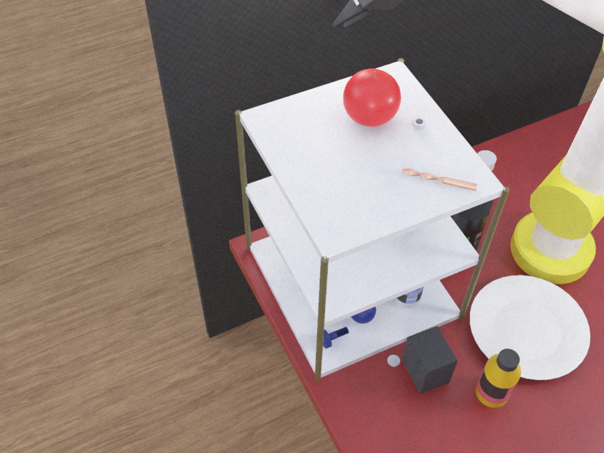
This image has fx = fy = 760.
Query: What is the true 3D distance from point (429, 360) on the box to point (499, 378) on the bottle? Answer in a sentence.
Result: It's about 10.1 centimeters.
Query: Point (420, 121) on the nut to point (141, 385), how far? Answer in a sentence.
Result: It's about 122 centimeters.
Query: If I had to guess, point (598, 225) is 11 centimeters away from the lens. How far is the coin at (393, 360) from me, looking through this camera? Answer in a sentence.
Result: The depth is 119 centimeters.
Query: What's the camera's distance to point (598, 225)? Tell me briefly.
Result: 135.5 centimeters, roughly.
